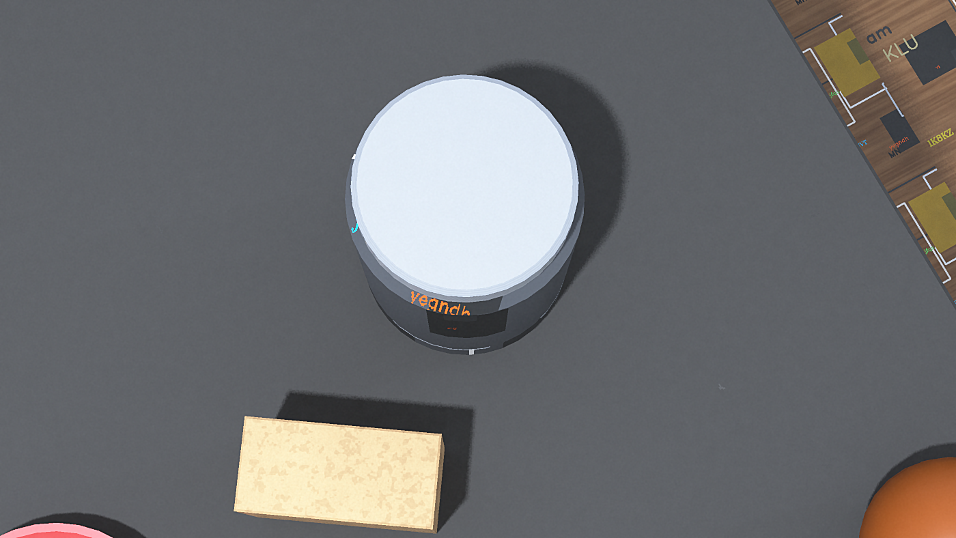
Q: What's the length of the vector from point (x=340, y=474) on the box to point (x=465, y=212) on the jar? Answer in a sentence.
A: I get 0.106 metres.
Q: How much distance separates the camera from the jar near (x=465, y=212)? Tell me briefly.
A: 0.53 metres or so.
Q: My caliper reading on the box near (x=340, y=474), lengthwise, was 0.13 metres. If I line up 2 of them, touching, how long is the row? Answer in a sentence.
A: It works out to 0.26 metres.
